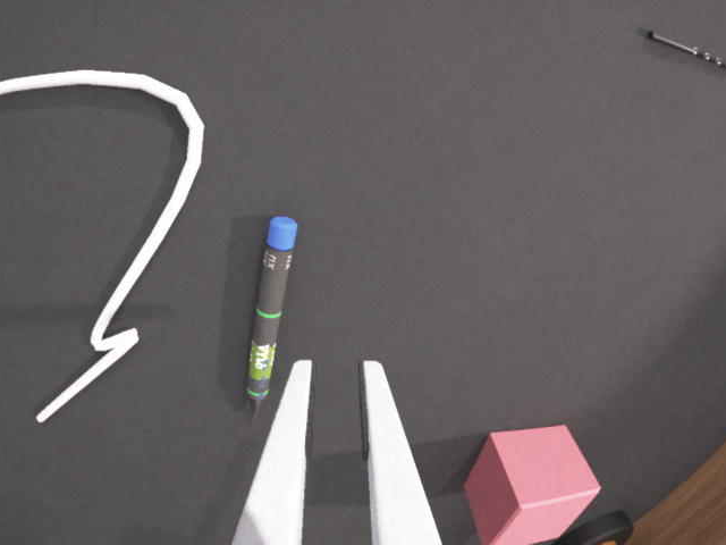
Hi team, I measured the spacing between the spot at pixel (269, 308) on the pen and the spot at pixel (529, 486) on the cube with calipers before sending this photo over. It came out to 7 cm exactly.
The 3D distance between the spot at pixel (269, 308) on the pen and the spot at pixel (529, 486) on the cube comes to 7 cm.
